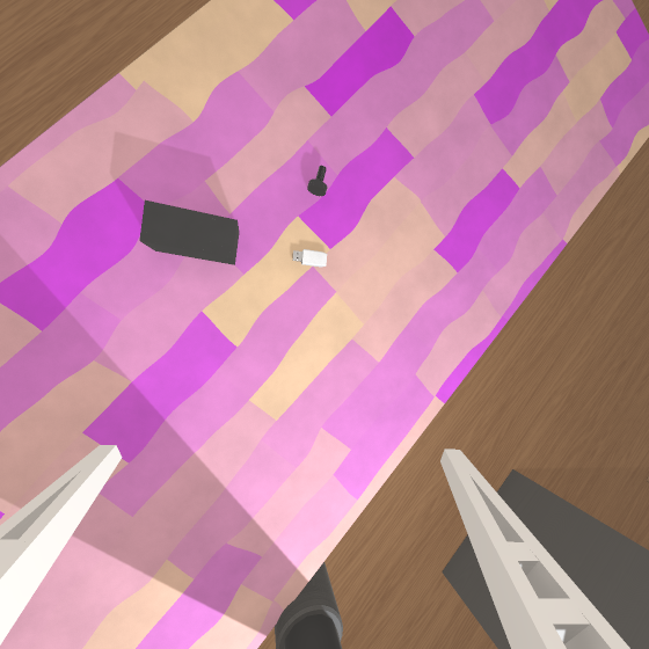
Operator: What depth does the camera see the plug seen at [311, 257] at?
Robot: 0.348 meters
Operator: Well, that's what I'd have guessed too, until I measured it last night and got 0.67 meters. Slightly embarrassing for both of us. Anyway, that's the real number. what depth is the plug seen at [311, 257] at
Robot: 0.67 meters
